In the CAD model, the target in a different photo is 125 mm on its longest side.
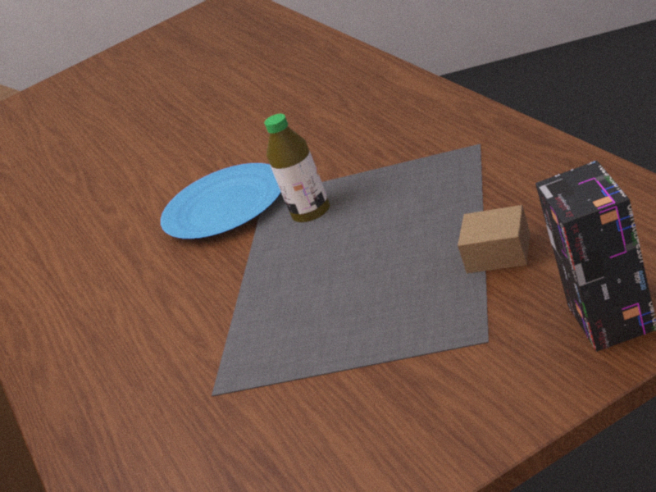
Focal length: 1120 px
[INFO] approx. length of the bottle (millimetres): 158
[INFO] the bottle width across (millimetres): 58
